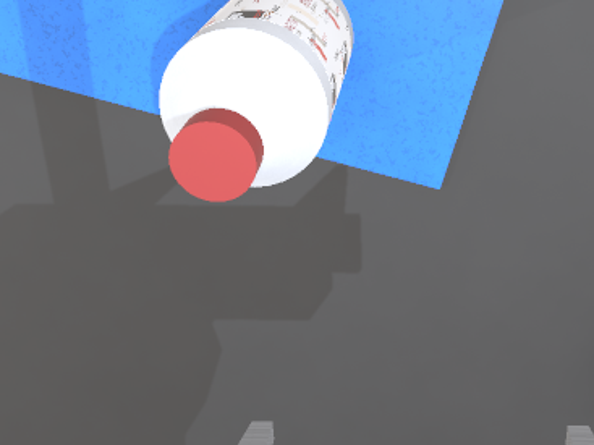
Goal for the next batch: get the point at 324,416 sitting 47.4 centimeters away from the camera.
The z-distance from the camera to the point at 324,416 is 54 centimeters.
